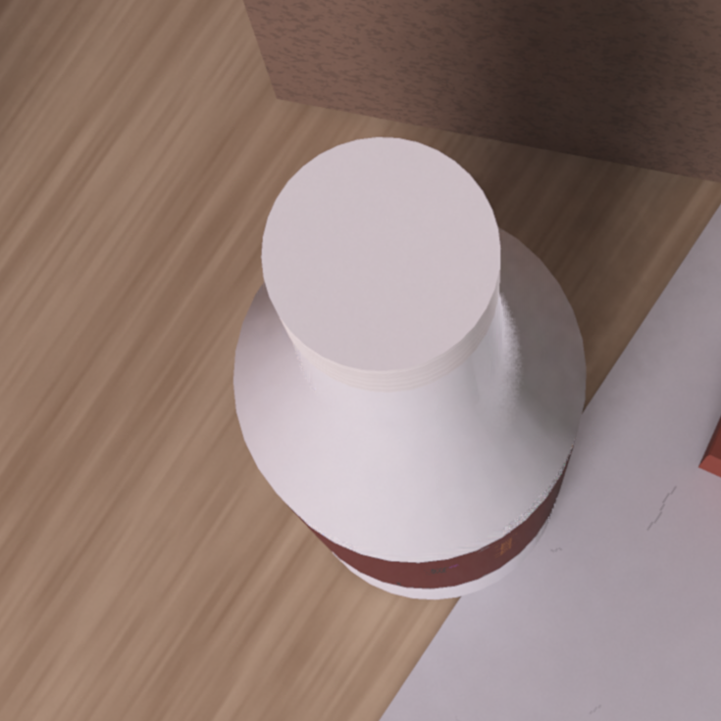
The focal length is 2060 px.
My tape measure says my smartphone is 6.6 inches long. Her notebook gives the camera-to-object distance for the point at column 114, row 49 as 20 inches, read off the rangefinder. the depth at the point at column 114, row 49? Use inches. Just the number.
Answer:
20
